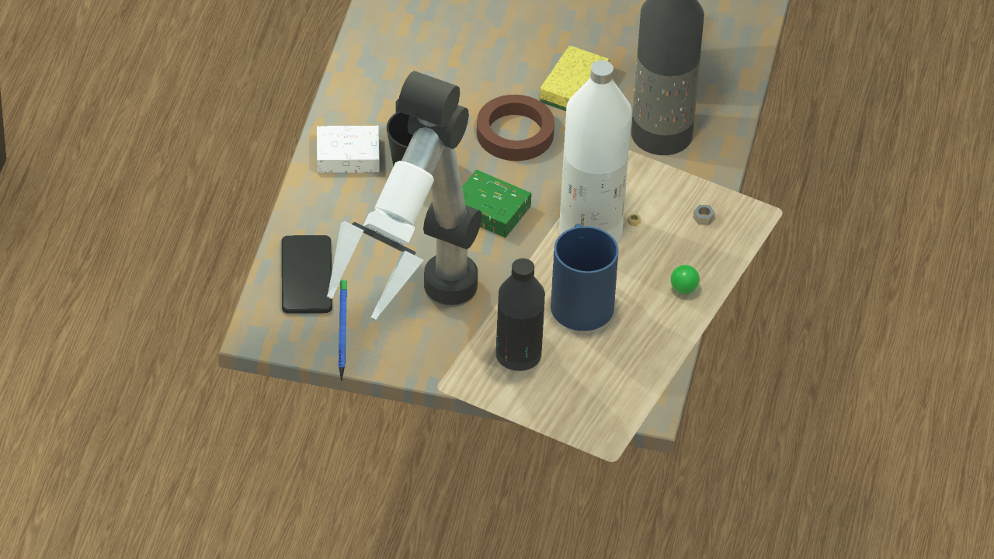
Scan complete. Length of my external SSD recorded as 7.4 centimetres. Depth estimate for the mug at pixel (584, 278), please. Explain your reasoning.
Real span ≈ 14.2 cm
Opposite edges: (580, 330), (588, 226)
Apparent span = √((588 - 580)² + (330 - 226)²) = 104 px
Focal length ≈ 3840 px
Depth = focal length · real span / apparent span = 3840 · 14.2 / 104 = 524.3 cm
